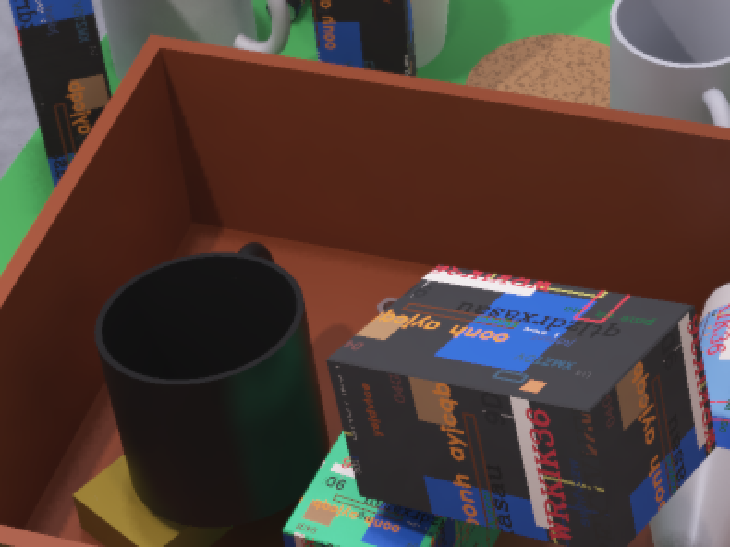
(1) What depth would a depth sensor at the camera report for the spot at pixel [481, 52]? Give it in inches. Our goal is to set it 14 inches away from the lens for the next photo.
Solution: 47.5 inches
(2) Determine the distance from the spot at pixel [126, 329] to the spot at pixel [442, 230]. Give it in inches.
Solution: 7.4 inches
